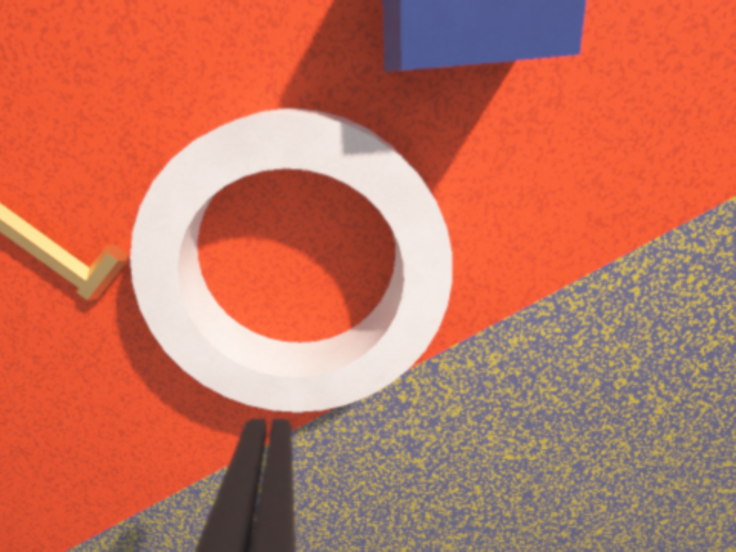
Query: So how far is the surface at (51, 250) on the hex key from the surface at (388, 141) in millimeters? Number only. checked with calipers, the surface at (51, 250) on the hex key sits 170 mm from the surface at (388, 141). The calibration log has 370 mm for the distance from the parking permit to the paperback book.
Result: 170
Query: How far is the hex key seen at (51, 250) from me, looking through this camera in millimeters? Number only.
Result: 215
